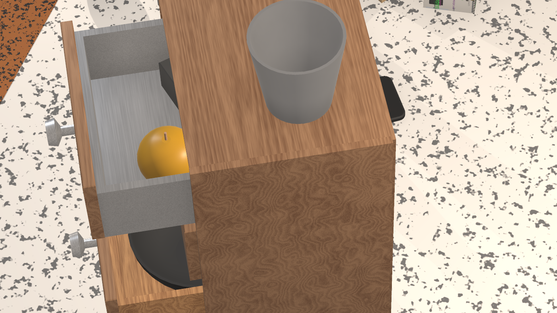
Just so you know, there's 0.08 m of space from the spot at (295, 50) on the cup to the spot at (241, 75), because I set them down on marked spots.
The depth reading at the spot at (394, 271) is 2.99 m.
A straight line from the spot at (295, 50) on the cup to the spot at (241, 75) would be 0.08 m long.
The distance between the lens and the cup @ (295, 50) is 2.36 m.
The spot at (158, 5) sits 3.34 m from the camera.
